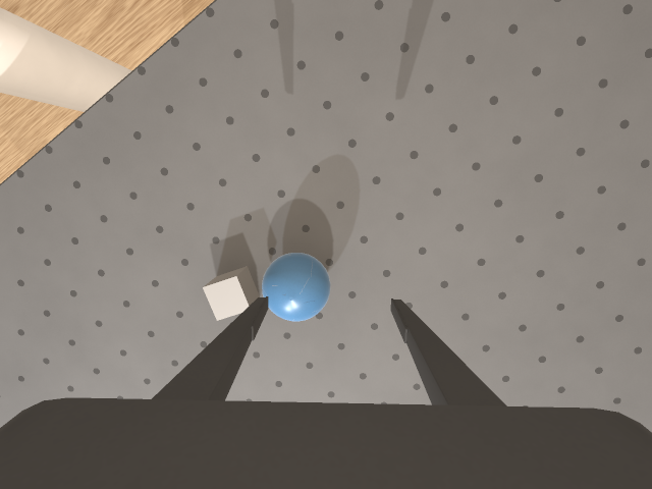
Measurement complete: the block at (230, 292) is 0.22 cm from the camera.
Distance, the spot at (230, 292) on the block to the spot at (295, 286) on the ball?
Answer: 0.049 metres
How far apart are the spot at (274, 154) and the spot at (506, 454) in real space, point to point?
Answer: 0.21 metres
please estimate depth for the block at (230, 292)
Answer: I think there's been a mix-up: it looks like 0.217 metres, not 0.22 cm.
